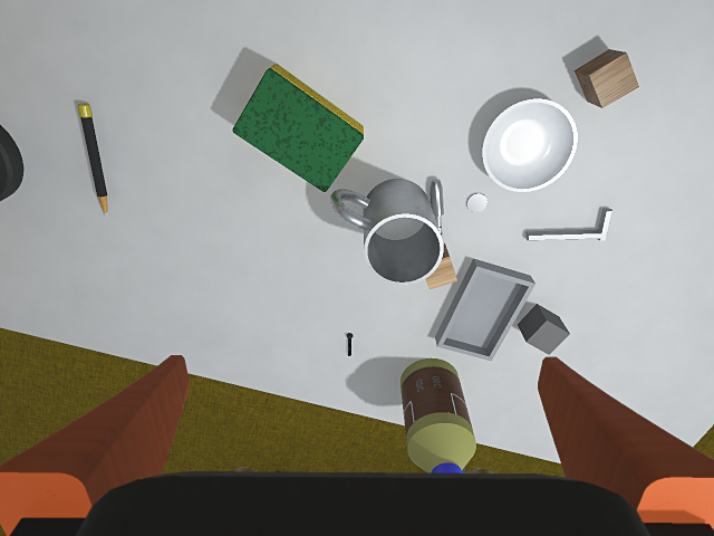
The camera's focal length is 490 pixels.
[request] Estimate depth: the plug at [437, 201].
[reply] 46.5 cm
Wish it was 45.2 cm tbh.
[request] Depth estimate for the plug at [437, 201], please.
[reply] 46.5 cm
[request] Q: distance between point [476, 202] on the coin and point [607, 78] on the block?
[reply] 14.7 cm
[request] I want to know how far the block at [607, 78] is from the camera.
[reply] 39.5 cm
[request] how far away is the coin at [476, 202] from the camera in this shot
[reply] 47.6 cm
